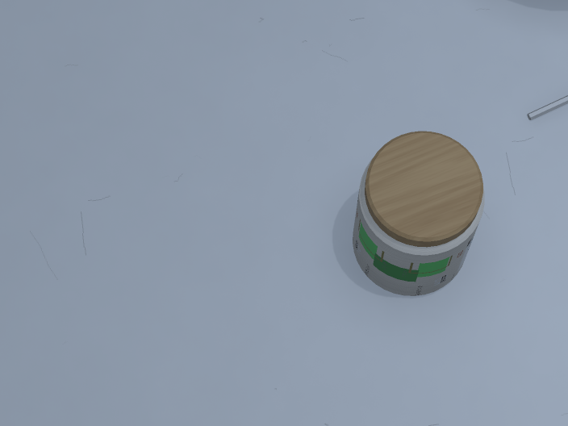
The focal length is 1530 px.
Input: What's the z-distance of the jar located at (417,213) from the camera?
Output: 93.6 cm
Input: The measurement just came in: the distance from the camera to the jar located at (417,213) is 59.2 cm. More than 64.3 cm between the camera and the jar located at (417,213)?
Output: No
